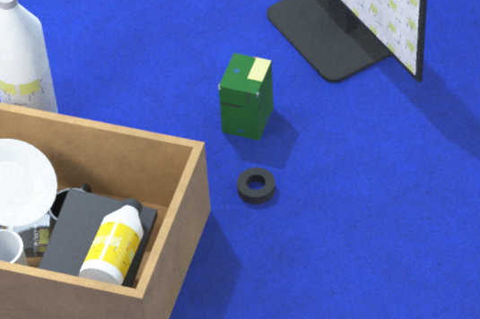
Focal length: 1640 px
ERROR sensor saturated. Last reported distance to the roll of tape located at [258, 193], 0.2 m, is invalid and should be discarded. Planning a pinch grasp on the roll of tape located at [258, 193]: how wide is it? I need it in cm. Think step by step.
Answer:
Depth ≈ 265.9 cm
Endpoints: (237, 185), (274, 185)
Apparent span = 274 − 237 = 37 px
Actual span = depth × apparent span / focal length = 265.9 × 37 / 1640 = 6.0 cm
